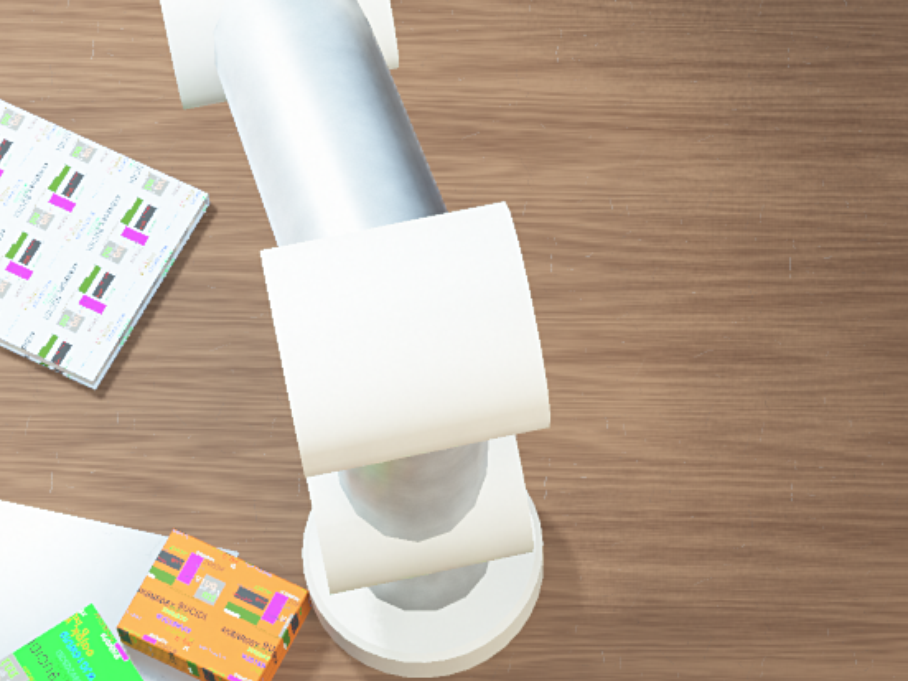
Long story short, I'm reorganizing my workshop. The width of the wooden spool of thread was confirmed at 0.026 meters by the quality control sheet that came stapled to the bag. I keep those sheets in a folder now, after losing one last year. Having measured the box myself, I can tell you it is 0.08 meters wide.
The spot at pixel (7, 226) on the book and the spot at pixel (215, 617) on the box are 0.25 meters apart.
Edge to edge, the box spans 0.08 meters.
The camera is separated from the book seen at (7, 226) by 1.94 meters.
